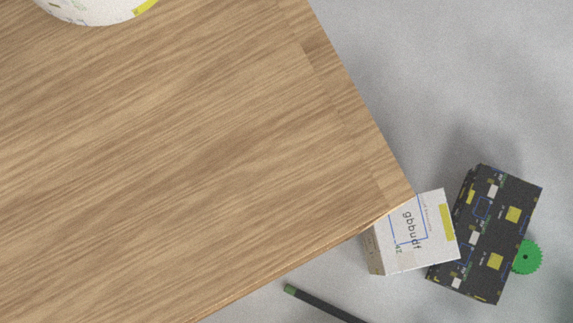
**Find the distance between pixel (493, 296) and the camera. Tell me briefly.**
About 880 millimeters.

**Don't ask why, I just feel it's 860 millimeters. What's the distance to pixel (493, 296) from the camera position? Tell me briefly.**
Approximately 880 millimeters.

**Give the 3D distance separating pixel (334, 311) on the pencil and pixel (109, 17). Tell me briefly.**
Roughly 583 millimeters.

